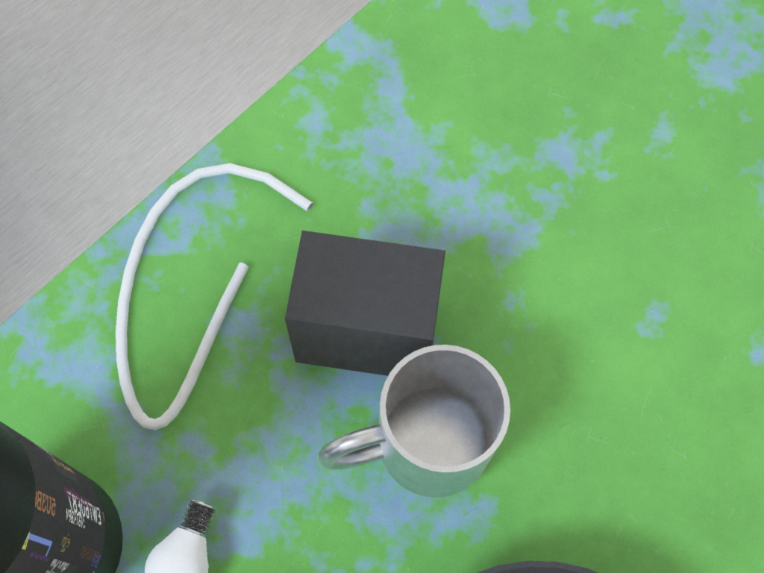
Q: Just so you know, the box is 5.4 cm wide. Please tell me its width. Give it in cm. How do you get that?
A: Physical size = 5.4 cm (as stated)
So the width is 5.4 cm.
